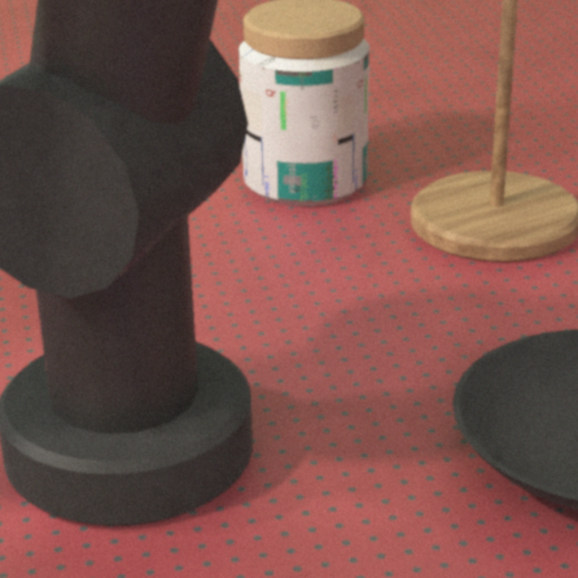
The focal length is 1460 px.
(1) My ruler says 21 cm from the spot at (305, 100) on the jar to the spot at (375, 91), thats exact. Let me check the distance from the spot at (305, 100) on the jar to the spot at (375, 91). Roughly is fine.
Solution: 21 cm
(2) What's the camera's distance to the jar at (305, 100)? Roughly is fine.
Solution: 85 cm
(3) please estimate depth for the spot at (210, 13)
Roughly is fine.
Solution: 55 cm
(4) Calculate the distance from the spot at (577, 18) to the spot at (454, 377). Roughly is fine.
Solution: 55 cm
